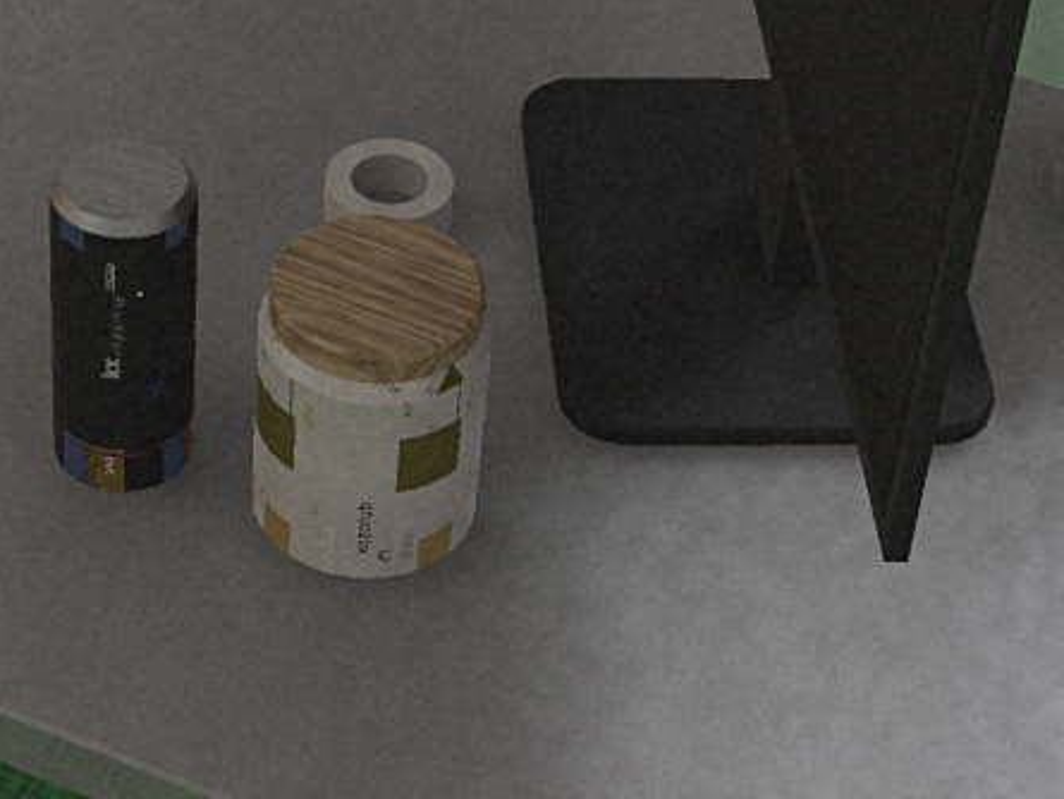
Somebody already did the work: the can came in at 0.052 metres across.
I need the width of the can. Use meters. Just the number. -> 0.052
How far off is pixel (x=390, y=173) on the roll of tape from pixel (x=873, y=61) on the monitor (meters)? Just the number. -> 0.321
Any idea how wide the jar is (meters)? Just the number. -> 0.081
